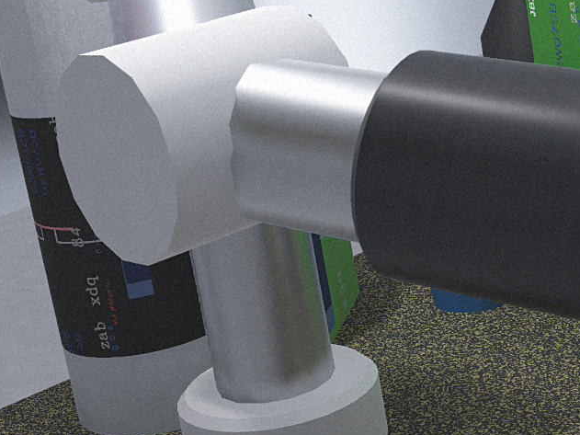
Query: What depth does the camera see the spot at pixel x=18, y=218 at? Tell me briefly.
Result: Roughly 206.2 inches from the viewpoint.
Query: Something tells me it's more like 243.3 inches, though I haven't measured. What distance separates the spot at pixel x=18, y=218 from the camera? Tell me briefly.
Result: Around 206.2 inches.
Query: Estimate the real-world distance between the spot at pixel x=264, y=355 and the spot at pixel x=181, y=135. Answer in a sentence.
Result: I'd say 7.6 inches.
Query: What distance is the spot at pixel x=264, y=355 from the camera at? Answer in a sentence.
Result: That's 22.9 inches.
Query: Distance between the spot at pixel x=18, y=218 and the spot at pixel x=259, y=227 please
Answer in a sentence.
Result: It comes to 187.9 inches.
